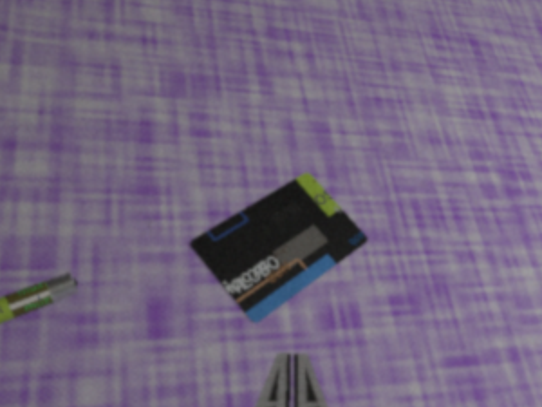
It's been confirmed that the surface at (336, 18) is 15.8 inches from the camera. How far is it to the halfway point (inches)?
7.9 inches
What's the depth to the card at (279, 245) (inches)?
11.4 inches
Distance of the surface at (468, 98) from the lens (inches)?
15.5 inches
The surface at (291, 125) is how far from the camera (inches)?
13.3 inches
